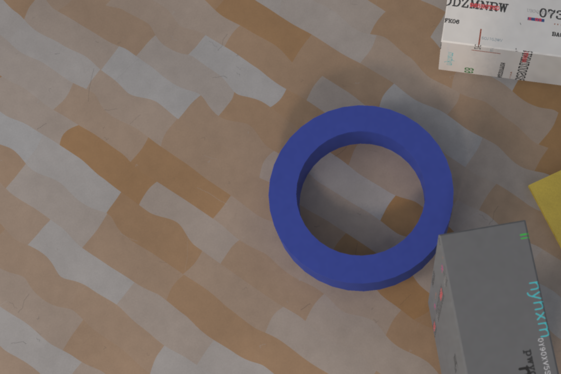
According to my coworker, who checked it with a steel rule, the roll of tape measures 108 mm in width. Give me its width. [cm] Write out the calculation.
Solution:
Real span ≈ 10.8 cm (as stated)
So the width is 10.8 cm.
